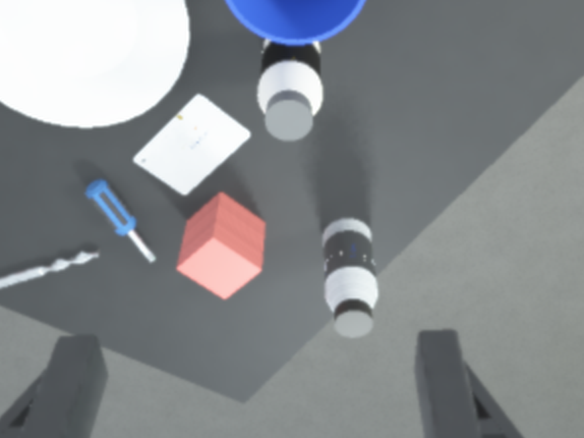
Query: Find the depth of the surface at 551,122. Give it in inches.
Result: 54.1
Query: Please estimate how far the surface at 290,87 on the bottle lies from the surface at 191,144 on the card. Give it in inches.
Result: 6
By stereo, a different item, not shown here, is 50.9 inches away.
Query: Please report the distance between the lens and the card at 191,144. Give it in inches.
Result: 21.5
